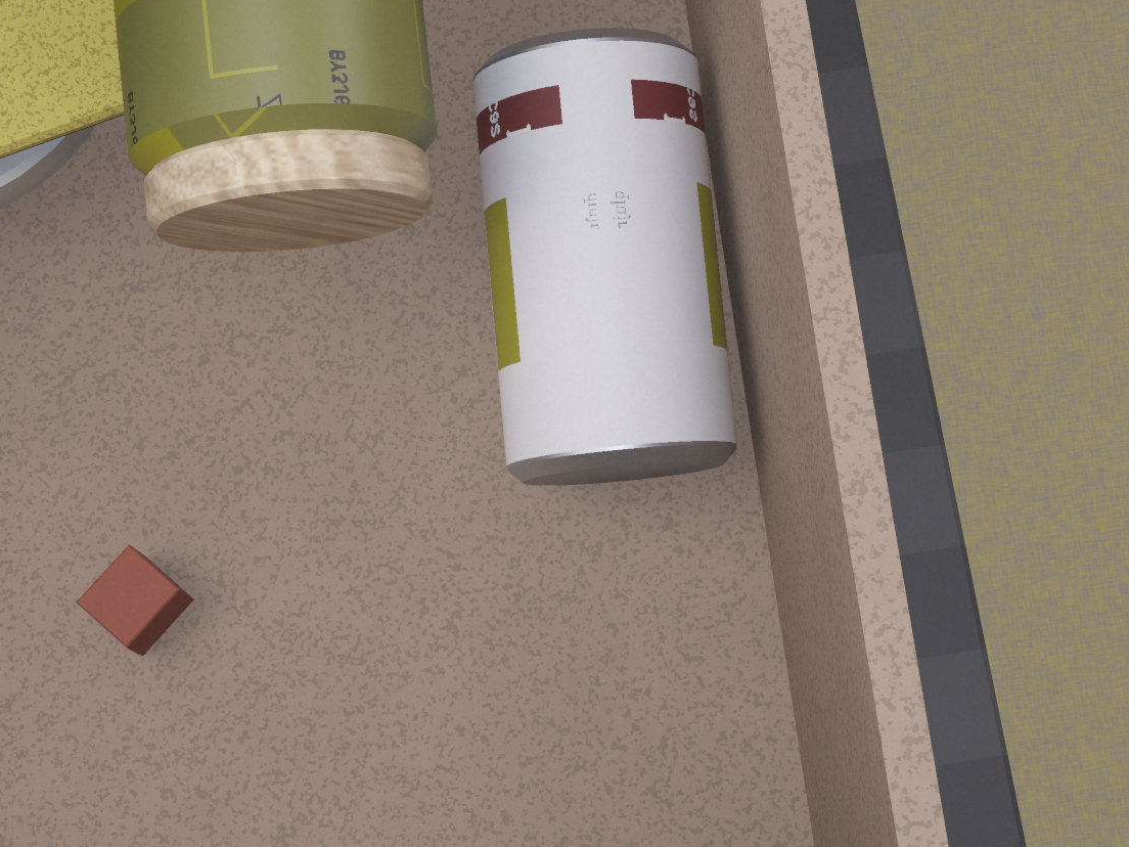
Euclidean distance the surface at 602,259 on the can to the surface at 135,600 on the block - 16.8 centimetres
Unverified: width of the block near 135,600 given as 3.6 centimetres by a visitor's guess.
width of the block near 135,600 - 2.4 centimetres
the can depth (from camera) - 53.3 centimetres
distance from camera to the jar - 47.2 centimetres
